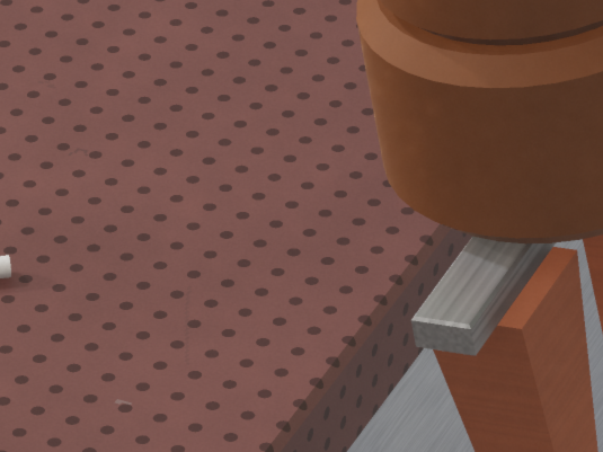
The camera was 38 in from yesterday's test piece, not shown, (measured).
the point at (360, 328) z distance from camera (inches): 40.8
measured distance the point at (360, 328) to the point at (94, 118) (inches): 4.2
